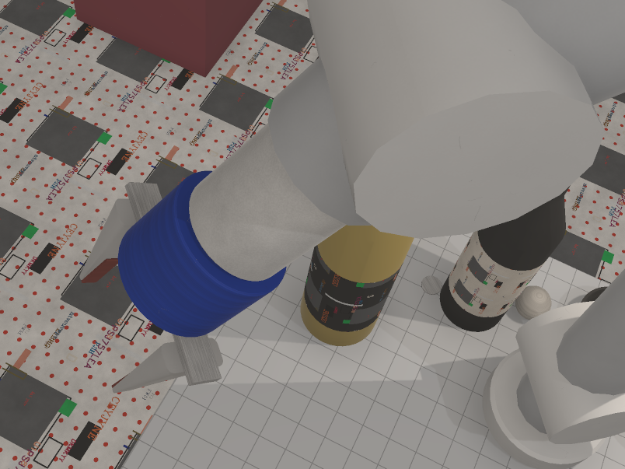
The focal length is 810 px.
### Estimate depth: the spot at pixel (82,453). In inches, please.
64.6 inches

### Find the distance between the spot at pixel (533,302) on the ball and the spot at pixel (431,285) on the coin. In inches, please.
4.6 inches

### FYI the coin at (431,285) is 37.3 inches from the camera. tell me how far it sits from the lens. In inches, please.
37.3 inches

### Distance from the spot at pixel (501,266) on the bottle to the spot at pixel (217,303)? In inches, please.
17.6 inches

